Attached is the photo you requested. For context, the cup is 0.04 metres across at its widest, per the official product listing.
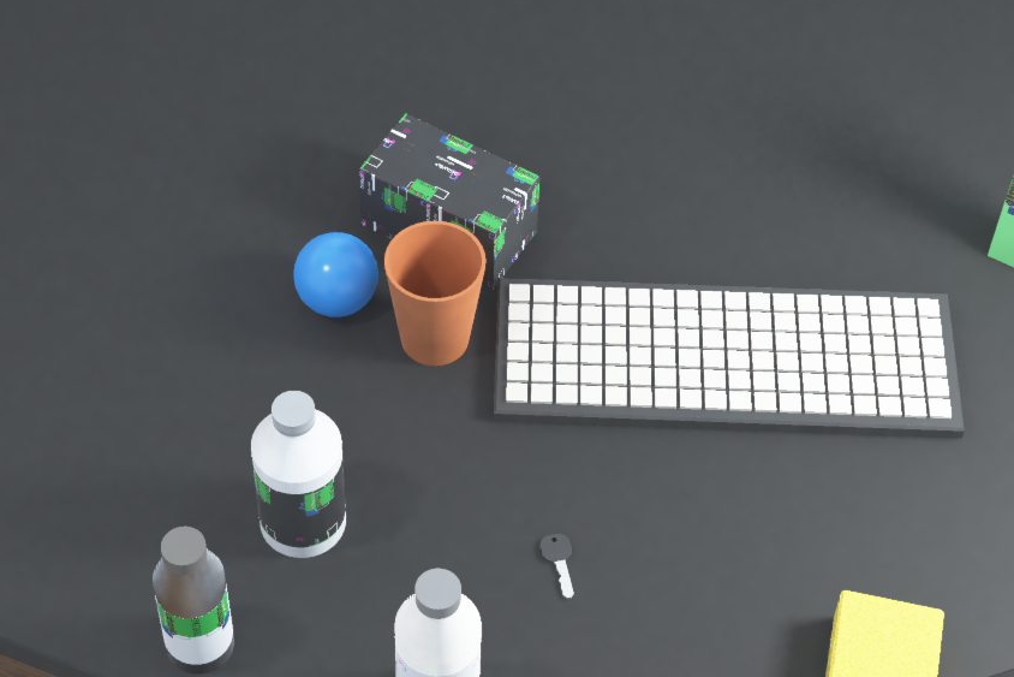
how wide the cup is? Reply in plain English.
0.04 metres, going by the figure you gave.

